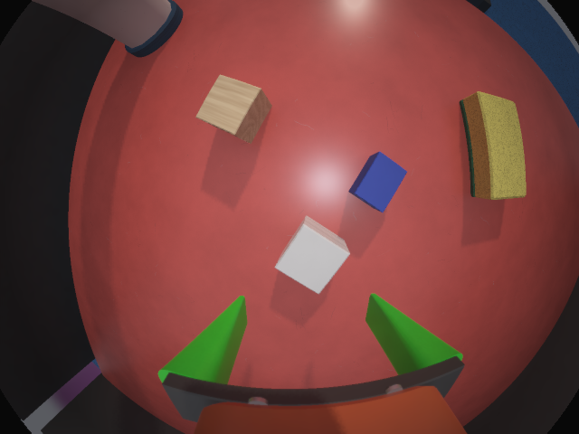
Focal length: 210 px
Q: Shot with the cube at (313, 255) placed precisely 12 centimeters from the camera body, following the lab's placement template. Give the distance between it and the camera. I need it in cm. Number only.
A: 12
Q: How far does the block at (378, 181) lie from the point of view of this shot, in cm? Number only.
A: 11.5
